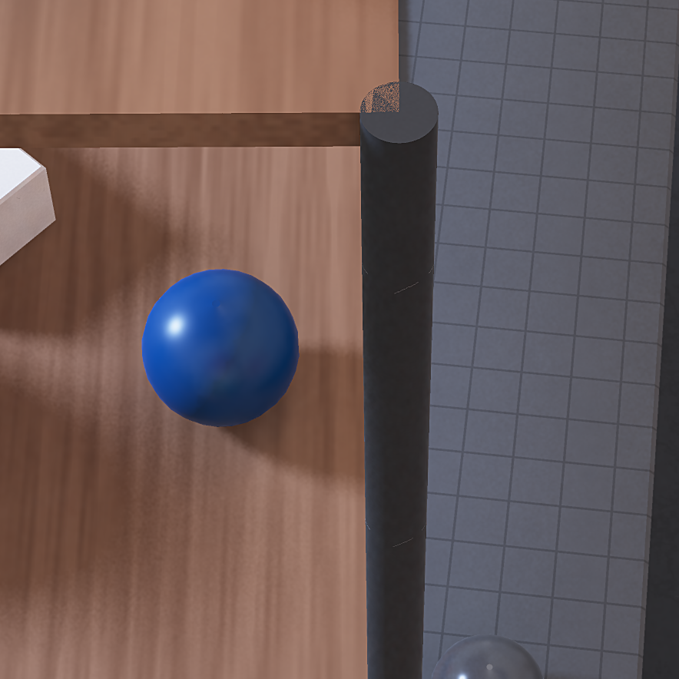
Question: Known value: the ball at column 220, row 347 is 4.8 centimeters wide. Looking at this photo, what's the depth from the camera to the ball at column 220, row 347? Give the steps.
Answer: Real size ≈ 4.8 cm, as given
Opposite edges: (142, 347), (298, 347)
Apparent size = 298 - 142 = 156 px
Focal length ≈ 2420 px
Depth = focal length × real size / apparent size = 2420 × 4.8 / 156 = 74.5 cm
